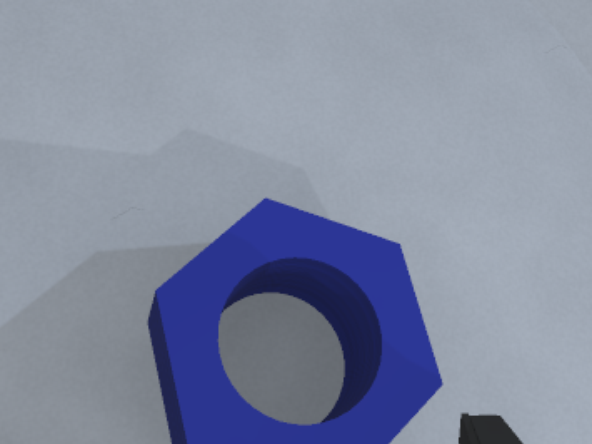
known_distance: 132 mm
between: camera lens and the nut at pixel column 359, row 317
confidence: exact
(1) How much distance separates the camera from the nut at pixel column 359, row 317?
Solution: 132 mm.
